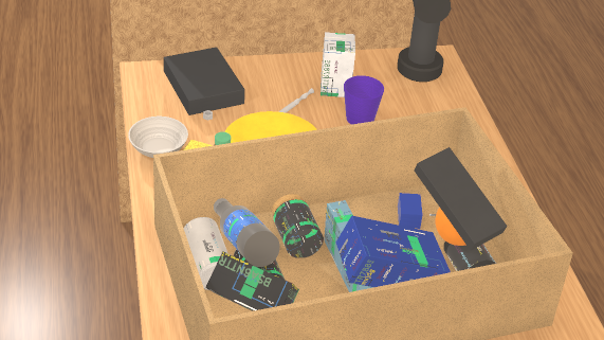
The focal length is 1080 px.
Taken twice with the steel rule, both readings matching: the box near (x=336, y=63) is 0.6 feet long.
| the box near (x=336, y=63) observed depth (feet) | 10.2 |
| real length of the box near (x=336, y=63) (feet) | 0.6 |
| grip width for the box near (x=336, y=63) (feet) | 0.3 |
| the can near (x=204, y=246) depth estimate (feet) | 8.3 |
